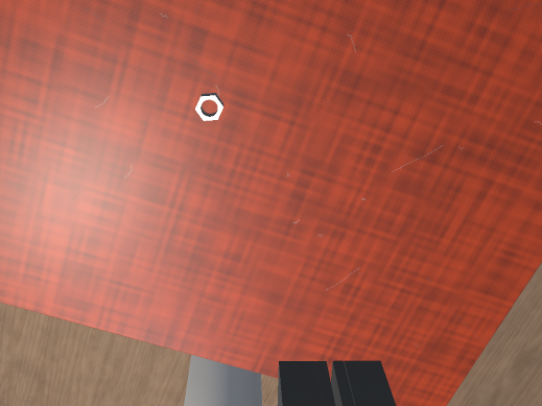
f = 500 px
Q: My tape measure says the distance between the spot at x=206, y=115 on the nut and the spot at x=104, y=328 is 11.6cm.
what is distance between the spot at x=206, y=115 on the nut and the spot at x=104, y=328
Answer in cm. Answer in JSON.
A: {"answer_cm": 11.6}
